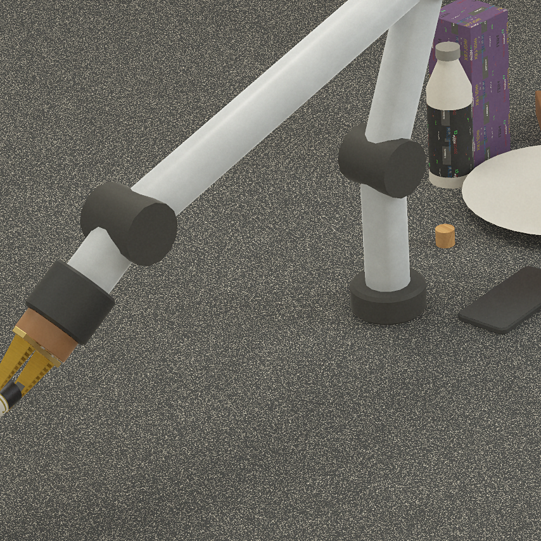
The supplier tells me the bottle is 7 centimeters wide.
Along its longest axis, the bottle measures 24 centimeters.
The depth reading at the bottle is 393 centimeters.
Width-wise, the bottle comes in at 7 centimeters.
